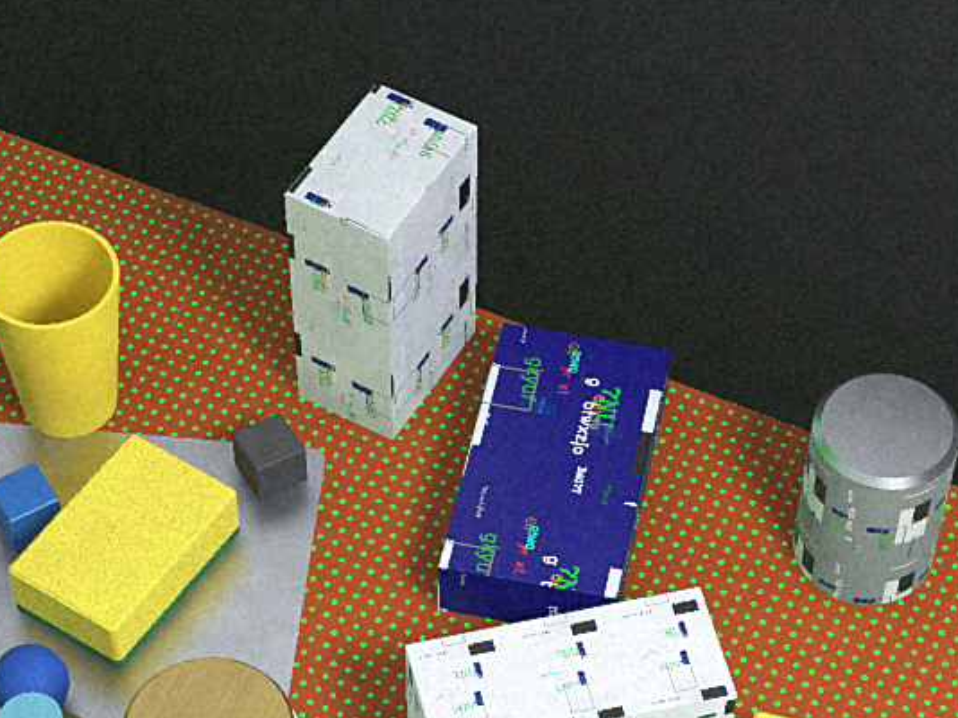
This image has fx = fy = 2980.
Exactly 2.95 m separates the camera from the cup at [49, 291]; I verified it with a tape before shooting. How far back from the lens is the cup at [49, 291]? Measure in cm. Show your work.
Depth = 295.0 cm (from the question)
No estimate is needed, so the answer is 295.0 cm.
